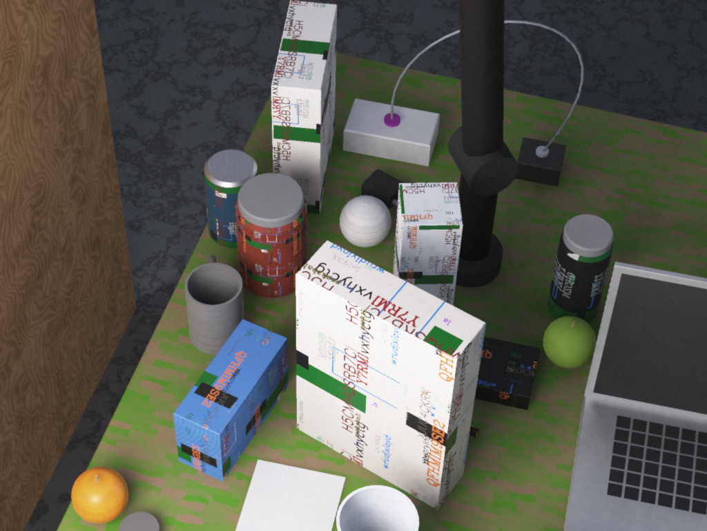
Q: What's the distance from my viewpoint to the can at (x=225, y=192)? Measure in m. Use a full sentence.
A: The scene depth at the can at (x=225, y=192) is 1.8 meters.
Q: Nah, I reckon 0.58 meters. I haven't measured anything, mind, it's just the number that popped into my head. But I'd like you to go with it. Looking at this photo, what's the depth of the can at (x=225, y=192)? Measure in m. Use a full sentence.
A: The depth of the can at (x=225, y=192) is 1.8 meters.
